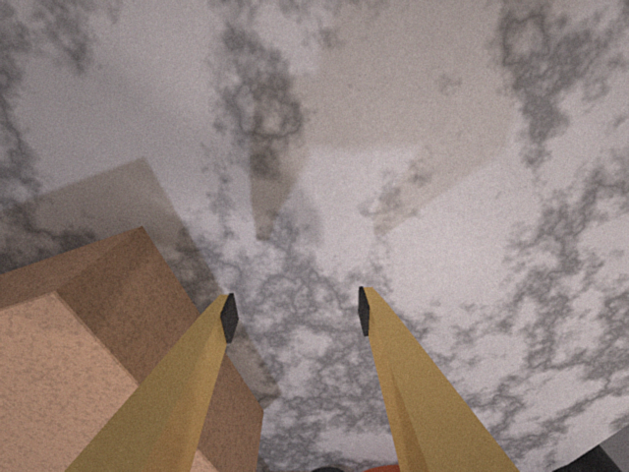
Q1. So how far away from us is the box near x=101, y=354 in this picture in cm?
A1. approx. 12.5 cm

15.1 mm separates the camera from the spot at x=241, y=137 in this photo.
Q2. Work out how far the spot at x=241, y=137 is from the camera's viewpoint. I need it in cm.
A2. That 15.1 mm doesn't fit this picture. I'd estimate 15.1 cm.

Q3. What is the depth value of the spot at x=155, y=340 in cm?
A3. approx. 15.3 cm

